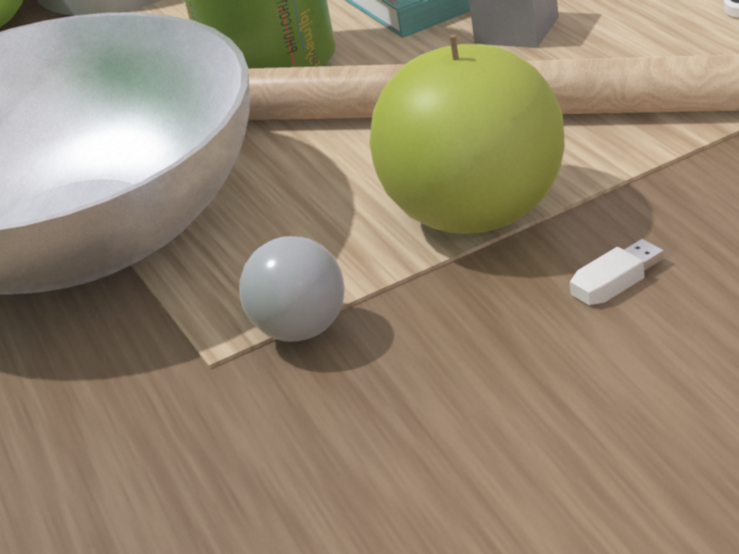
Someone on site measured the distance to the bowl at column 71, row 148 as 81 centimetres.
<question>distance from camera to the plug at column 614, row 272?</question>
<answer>65 centimetres from the camera.</answer>
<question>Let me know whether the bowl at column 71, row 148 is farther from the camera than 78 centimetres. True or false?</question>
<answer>True</answer>
